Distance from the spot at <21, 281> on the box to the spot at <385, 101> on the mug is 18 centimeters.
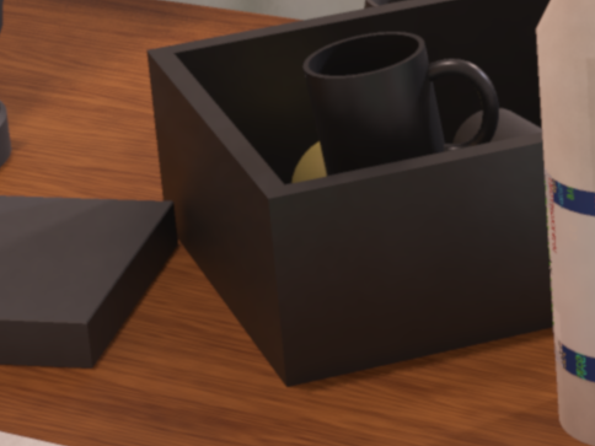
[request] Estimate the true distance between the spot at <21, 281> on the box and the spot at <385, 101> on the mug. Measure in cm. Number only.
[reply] 18
